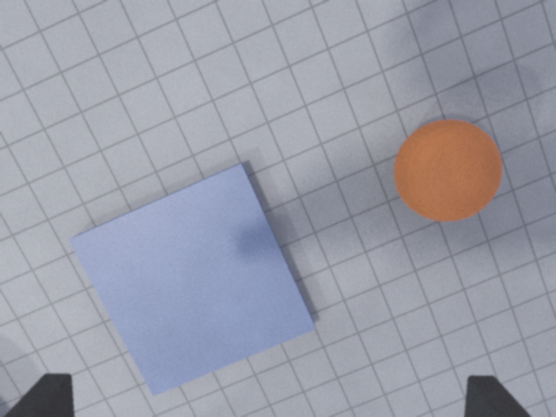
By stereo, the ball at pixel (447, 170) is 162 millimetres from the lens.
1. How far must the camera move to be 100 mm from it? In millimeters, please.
It works out to 62 mm.
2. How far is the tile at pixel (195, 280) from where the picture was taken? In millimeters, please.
The camera is separated from the tile at pixel (195, 280) by 200 mm.
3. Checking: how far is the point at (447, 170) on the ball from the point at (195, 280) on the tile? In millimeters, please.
As the crow flies, the point at (447, 170) on the ball to the point at (195, 280) on the tile is 115 mm.
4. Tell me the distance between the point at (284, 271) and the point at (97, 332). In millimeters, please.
The segment joining the point at (284, 271) and the point at (97, 332) has a length of 94 mm.
